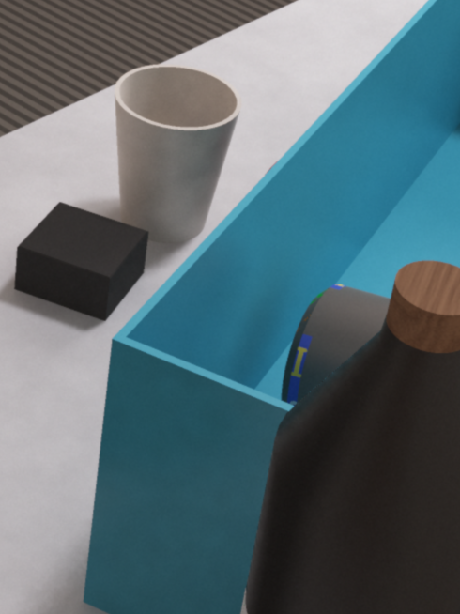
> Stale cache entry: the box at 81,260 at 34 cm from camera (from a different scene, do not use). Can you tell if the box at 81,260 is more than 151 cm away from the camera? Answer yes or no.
no
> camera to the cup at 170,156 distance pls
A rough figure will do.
103 cm
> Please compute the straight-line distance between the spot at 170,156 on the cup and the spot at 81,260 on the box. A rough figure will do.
9 cm
